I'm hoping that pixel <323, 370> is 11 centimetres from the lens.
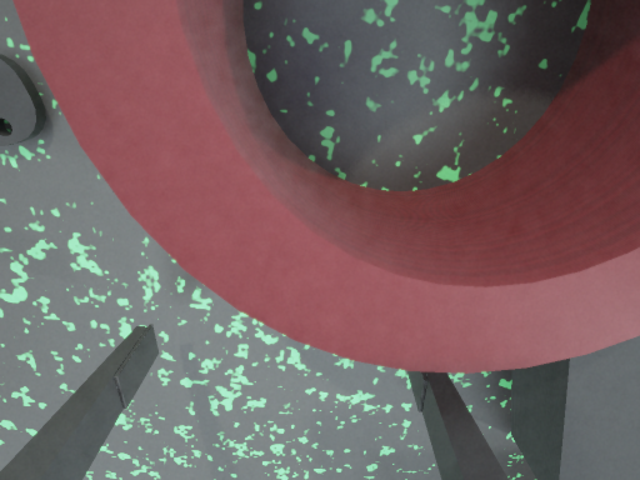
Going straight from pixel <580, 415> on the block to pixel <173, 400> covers 12 centimetres.
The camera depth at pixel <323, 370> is 12 centimetres.
